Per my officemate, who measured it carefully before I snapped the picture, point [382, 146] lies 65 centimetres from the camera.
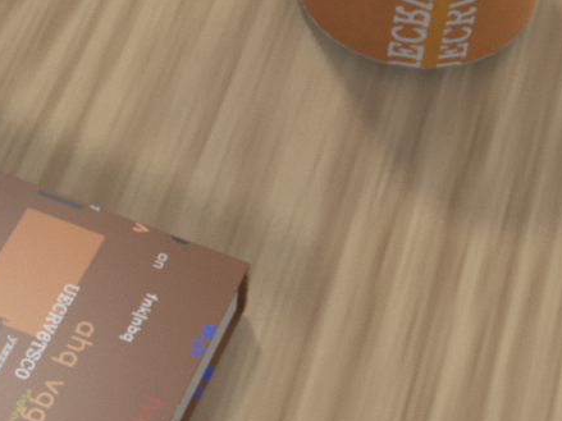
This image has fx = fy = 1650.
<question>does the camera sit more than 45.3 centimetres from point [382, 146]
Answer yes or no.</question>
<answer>Yes</answer>
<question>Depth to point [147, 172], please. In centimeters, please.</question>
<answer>Depth: 63.5 centimetres.</answer>
